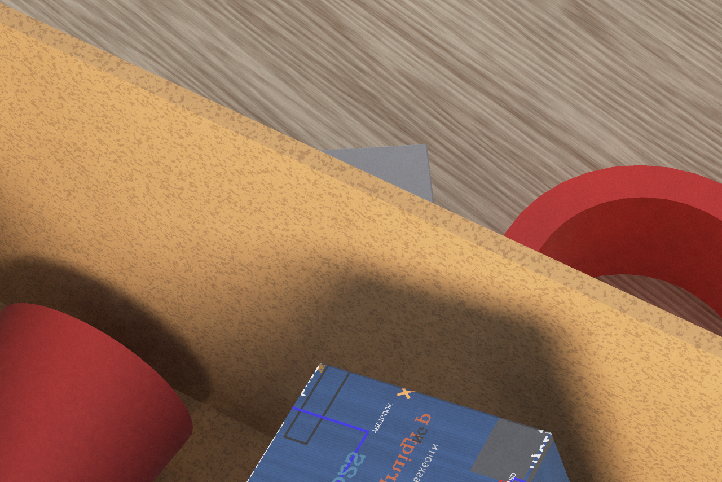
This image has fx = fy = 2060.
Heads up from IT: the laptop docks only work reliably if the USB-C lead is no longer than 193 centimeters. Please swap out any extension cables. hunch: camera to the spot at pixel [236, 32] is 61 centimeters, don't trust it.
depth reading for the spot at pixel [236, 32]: 72 centimeters
